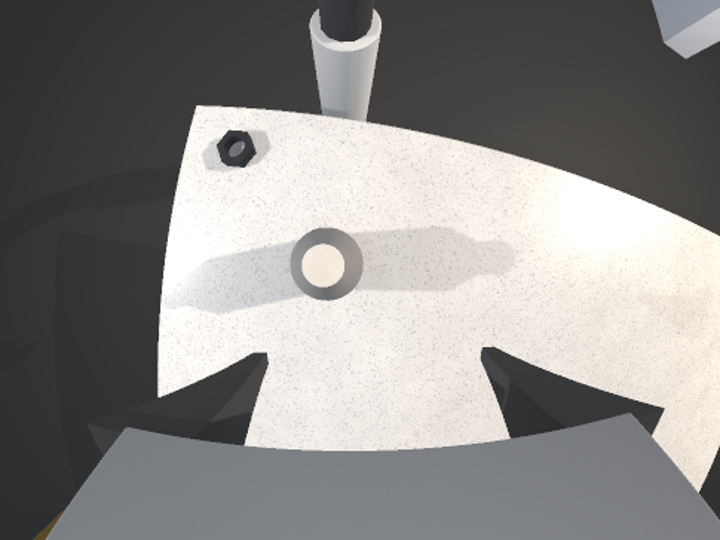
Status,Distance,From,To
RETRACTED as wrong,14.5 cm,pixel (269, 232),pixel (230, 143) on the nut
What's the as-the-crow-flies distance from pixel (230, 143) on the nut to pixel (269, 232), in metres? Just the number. 0.117
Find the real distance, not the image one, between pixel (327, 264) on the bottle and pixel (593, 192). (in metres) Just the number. 0.393
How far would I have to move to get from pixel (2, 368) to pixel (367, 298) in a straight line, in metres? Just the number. 2.142
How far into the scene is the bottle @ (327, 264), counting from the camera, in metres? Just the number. 0.242
